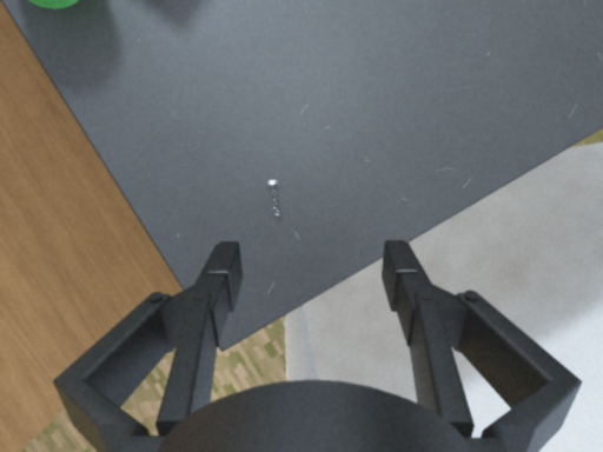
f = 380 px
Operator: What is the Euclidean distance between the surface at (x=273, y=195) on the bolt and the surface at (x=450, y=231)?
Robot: about 0.77 m
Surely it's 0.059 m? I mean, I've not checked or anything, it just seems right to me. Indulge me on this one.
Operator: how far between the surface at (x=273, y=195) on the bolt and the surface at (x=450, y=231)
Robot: about 0.77 m
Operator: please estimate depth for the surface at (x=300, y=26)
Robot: about 0.229 m
